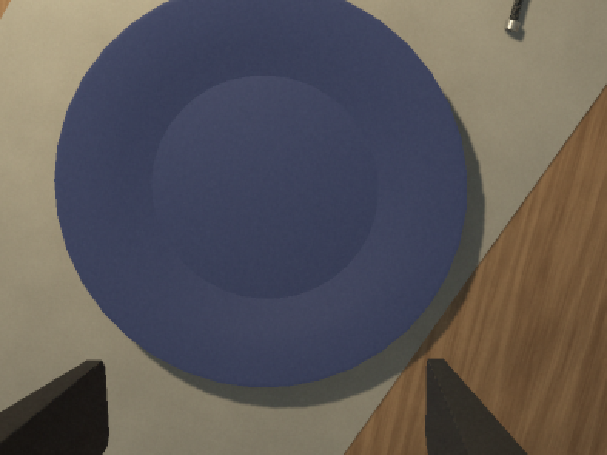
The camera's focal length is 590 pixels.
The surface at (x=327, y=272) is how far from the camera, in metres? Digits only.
0.408
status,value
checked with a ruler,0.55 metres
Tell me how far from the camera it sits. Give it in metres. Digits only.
0.55
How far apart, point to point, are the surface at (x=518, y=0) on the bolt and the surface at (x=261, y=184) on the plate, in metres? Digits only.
0.274
